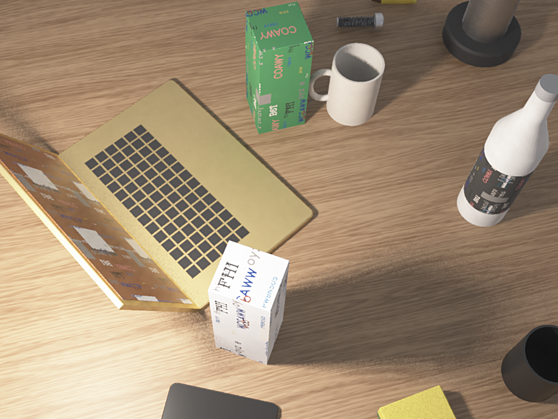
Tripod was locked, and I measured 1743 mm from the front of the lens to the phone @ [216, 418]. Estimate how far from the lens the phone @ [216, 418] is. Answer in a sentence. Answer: The range from the camera to the phone @ [216, 418] is 1743 mm.
